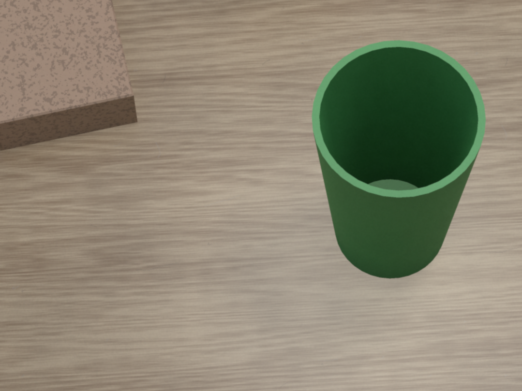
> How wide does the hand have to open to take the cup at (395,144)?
Probably around 0.067 metres.
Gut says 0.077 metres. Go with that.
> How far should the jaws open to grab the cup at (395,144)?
Around 0.067 metres across.
